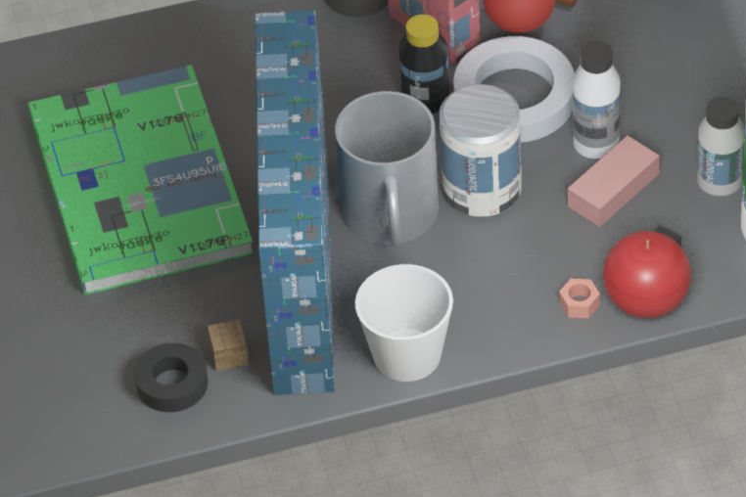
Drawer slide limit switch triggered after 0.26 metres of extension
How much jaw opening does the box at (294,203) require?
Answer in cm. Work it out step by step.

Distance: about 319.7 cm
Opposite edges: (259, 204), (328, 201)
Size in the image = sqrt((328 - 259)^2 + (204 - 201)^2) = 69 px
Focal length: about 3710 px
Physical size = distance * size in the image / focal length = 319.7 * 69 / 3710 = 5.9 cm
